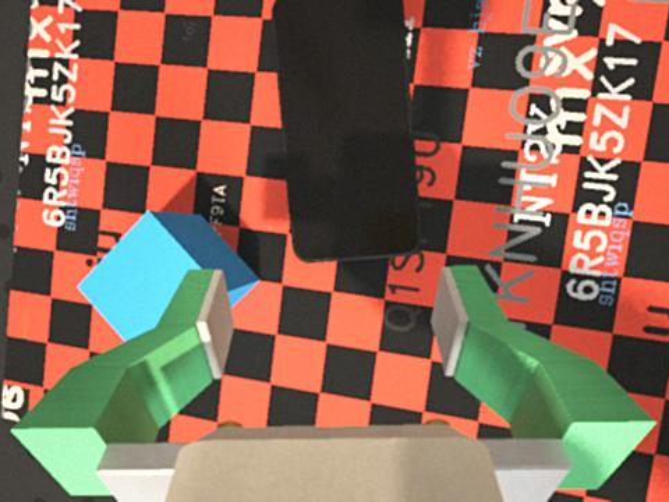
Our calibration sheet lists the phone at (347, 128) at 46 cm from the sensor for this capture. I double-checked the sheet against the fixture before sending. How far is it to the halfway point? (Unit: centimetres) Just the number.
23

